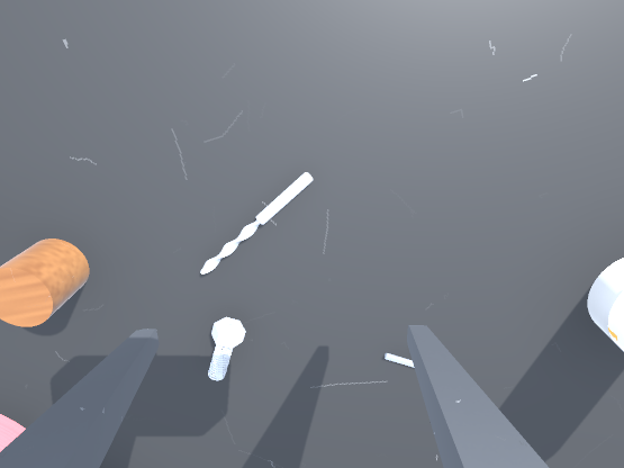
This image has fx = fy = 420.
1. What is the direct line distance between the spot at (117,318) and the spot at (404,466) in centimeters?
16.7 centimetres
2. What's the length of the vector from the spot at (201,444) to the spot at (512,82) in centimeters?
22.5 centimetres
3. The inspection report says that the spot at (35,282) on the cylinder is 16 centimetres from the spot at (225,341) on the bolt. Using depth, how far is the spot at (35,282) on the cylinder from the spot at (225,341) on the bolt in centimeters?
16 centimetres
